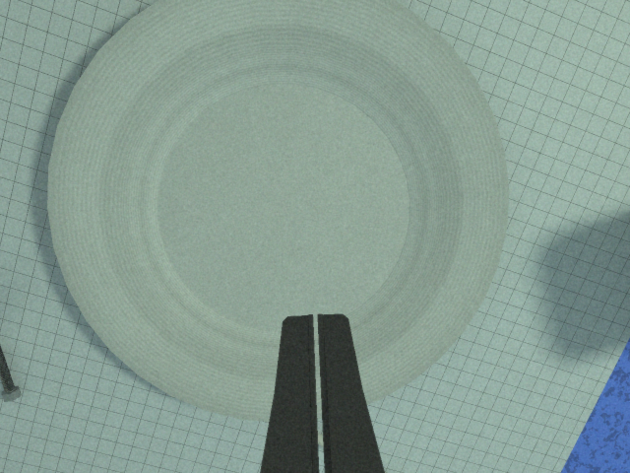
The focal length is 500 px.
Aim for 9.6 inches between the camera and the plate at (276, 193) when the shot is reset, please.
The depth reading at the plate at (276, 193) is 9.7 inches.
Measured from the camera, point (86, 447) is 10.9 inches away.
